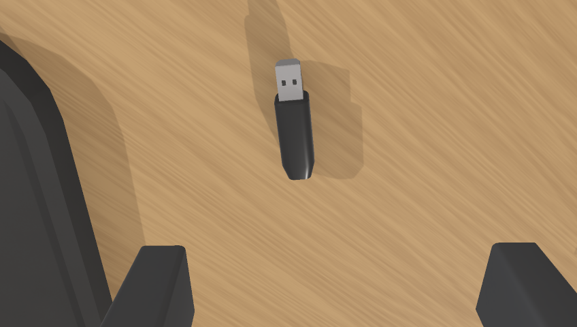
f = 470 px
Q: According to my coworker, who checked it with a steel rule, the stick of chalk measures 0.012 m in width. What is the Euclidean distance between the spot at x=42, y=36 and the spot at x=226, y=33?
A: 0.062 m
